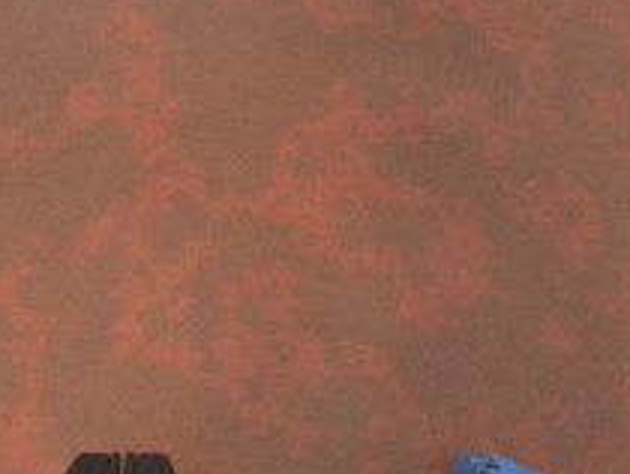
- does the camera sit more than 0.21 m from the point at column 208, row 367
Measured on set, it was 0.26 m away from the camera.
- yes
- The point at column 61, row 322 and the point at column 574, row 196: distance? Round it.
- about 0.33 m
